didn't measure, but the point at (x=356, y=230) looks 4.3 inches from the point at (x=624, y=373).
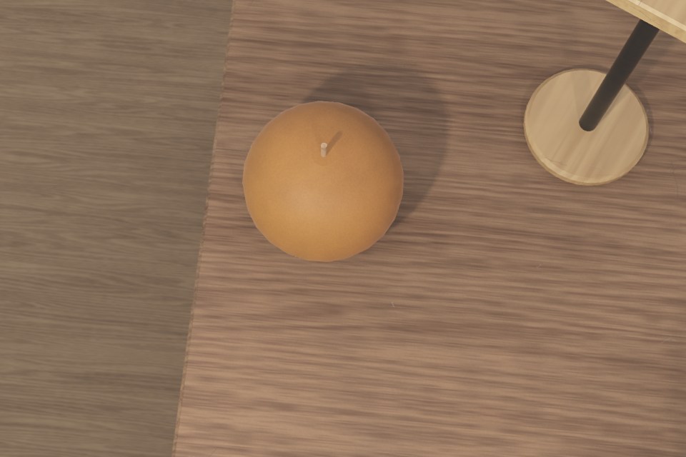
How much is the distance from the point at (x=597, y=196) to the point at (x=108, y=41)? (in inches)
around 34.4 inches
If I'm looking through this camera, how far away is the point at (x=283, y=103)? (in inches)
around 20.5 inches
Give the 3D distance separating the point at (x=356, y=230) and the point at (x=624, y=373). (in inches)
around 5.8 inches
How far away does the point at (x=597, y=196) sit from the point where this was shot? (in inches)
around 20.1 inches
